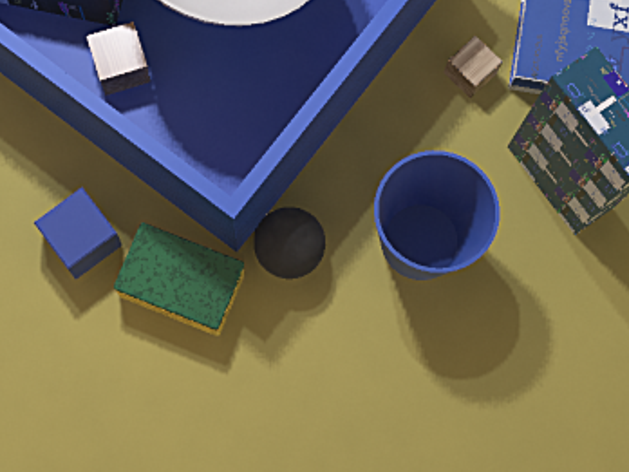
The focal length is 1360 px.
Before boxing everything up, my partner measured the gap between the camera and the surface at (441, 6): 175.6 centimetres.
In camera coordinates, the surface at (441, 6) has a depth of 175.6 centimetres.
